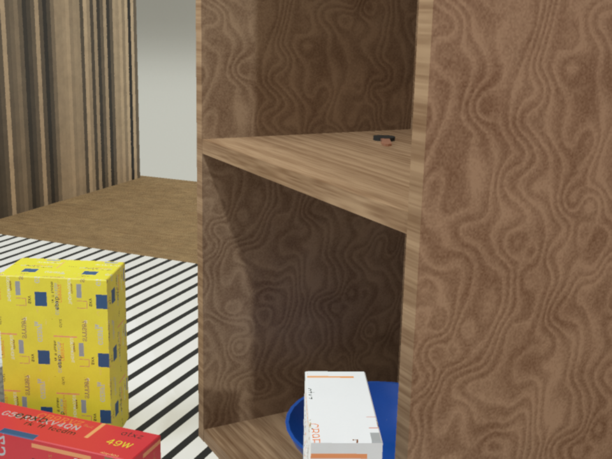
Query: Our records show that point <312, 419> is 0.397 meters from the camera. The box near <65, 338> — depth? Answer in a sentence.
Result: It's 0.673 meters away.
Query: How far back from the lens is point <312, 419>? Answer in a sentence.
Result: The depth is 0.397 meters.
